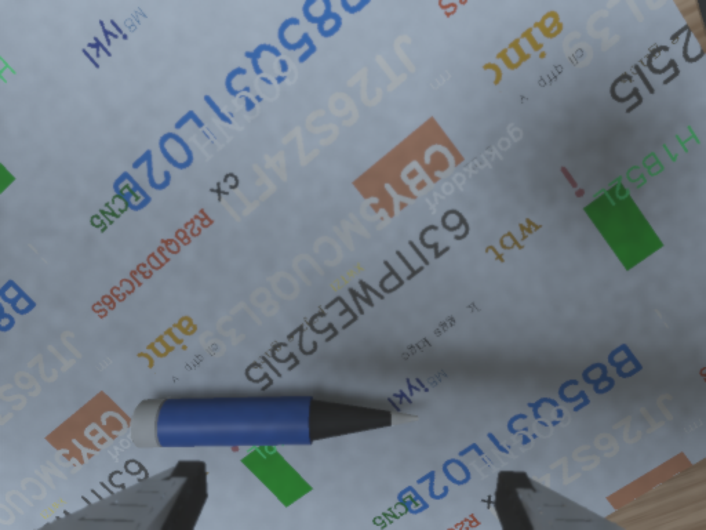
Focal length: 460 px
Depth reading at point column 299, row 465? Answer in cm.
About 17.6 cm.
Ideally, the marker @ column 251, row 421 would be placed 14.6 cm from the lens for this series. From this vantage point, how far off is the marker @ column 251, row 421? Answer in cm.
About 15.5 cm.
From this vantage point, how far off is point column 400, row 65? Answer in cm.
About 14.1 cm.
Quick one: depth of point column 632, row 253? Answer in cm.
About 15.3 cm.
